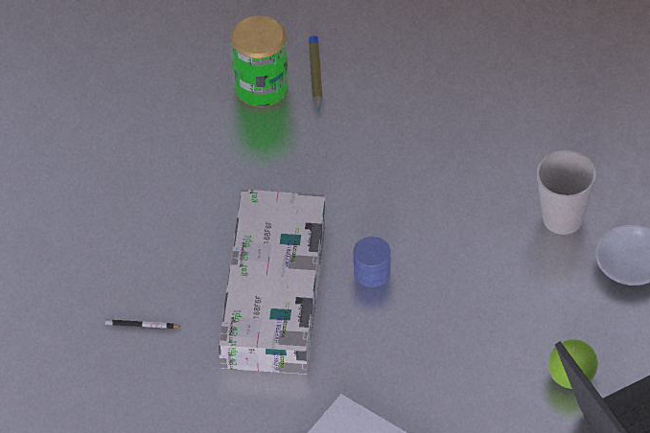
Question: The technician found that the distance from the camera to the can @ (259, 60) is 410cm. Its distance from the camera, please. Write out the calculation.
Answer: Distance = 410.0 cm (given)
Answer: 410.0 cm
